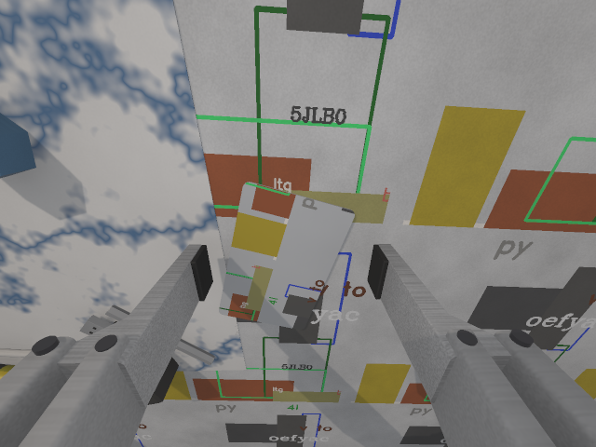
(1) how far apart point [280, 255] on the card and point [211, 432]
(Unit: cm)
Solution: around 20.6 cm
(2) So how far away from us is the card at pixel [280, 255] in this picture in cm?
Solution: around 12 cm
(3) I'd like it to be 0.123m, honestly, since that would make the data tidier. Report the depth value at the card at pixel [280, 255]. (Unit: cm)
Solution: around 12 cm
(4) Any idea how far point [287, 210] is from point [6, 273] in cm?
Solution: around 15.7 cm
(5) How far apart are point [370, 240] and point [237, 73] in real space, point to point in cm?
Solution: around 9.3 cm
